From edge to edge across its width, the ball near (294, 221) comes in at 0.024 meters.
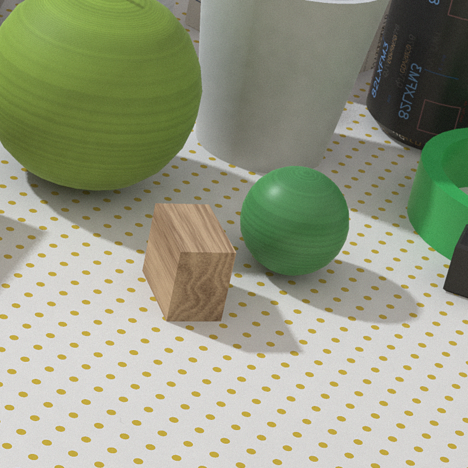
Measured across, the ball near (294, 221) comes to 0.024 meters.
